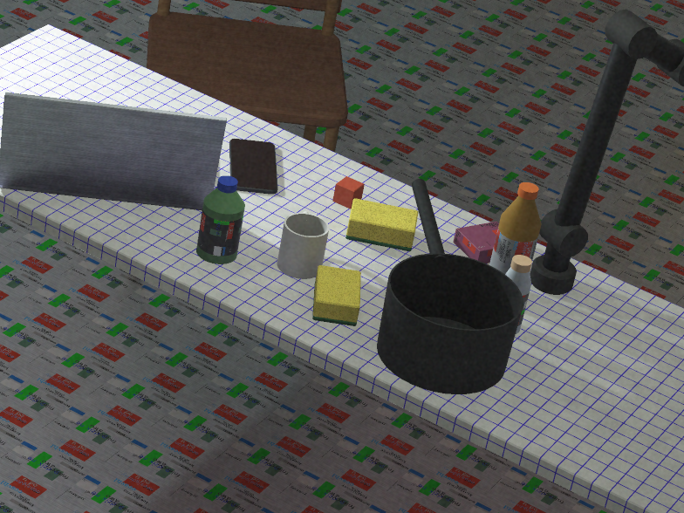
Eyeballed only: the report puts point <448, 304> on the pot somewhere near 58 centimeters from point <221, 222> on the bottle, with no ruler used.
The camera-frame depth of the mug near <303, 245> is 336 centimeters.
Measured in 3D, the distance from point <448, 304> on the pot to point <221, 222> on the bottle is 36 centimeters.
